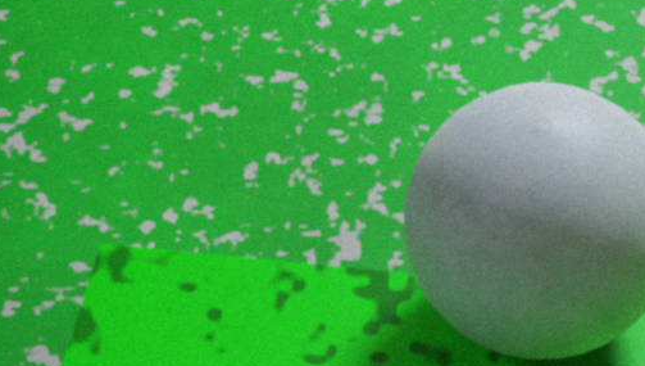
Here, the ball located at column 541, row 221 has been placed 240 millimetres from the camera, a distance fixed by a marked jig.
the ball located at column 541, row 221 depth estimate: 240 millimetres.
